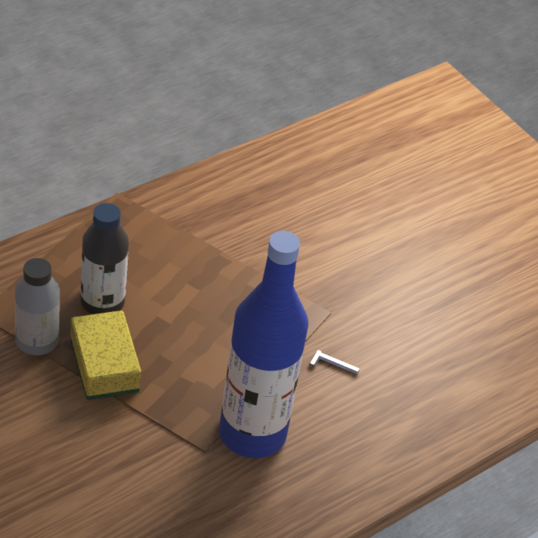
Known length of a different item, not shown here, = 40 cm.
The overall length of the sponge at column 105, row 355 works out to 10 cm.
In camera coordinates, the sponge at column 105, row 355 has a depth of 176 cm.
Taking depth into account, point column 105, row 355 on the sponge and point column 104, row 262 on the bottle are 11 cm apart.
